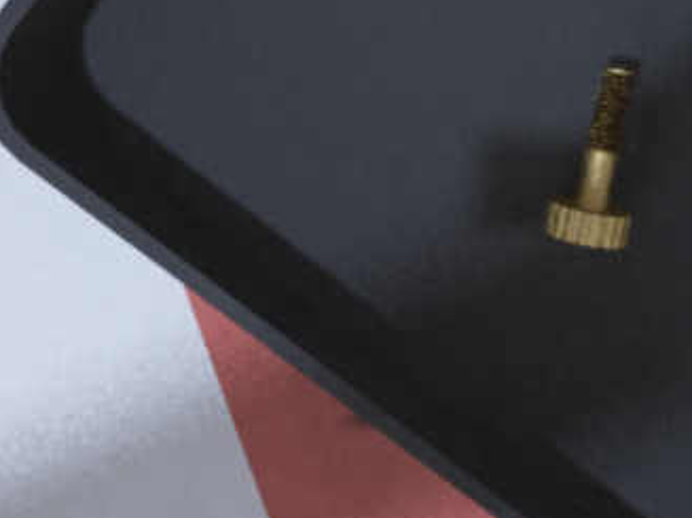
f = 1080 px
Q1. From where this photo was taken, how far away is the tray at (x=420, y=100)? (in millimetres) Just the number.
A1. 246

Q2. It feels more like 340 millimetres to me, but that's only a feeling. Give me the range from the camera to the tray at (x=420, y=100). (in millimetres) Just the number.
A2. 246

